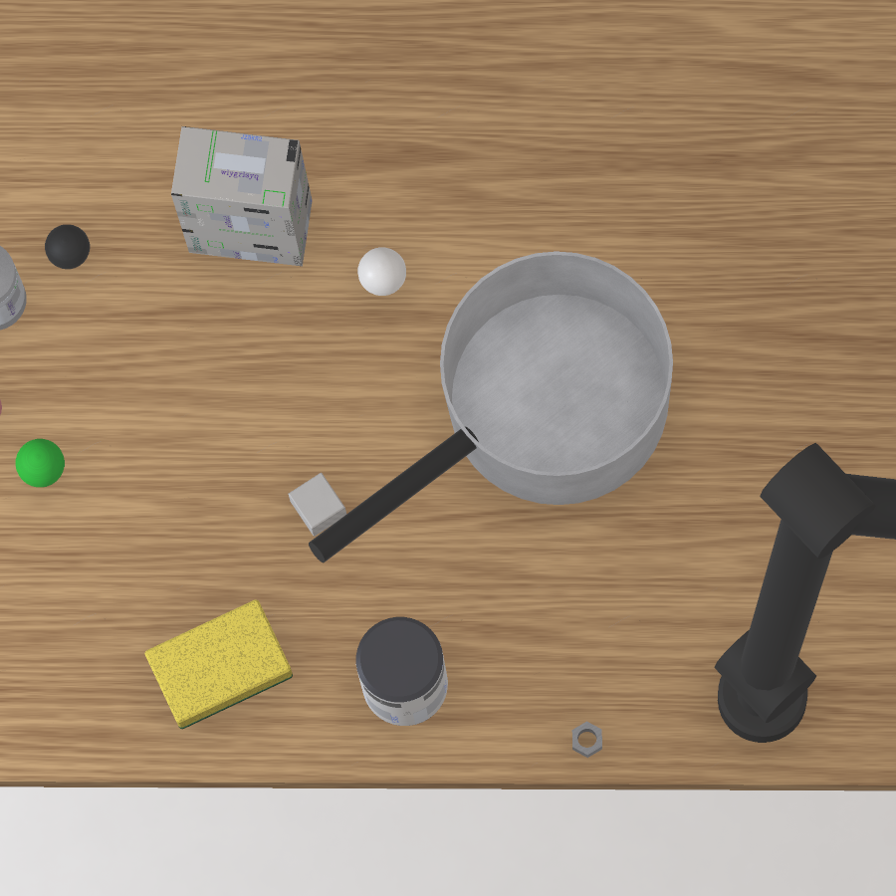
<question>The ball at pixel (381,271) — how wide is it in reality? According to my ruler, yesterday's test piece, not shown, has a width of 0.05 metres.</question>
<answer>I'd say 0.04 metres.</answer>
